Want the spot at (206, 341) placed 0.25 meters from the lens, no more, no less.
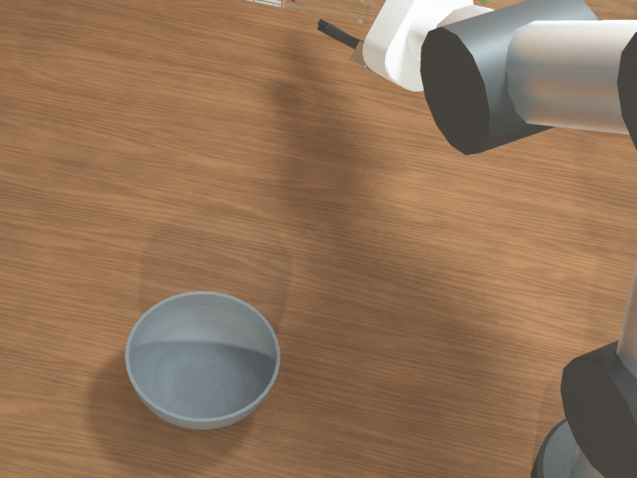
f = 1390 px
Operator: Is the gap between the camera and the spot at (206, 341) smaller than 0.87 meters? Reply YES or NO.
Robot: NO
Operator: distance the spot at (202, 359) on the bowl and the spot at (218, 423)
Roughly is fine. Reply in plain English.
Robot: It's about 0.1 meters.
